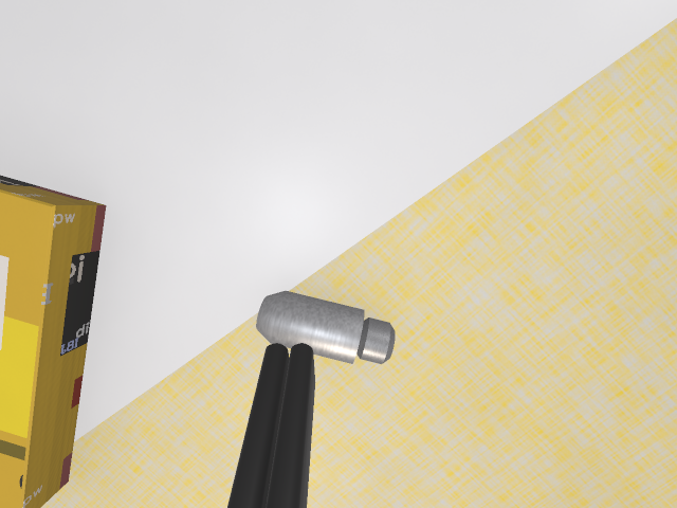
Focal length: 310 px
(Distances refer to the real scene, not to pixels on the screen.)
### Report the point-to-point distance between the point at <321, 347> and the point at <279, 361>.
About 3.1 cm.

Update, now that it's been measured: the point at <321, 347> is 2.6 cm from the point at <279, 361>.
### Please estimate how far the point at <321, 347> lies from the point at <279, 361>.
2.6 cm.

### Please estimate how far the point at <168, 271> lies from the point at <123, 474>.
About 9.6 cm.

